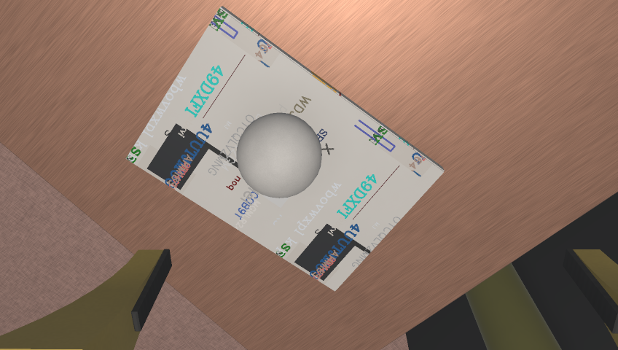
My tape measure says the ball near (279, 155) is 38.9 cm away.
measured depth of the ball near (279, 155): 38.9 cm
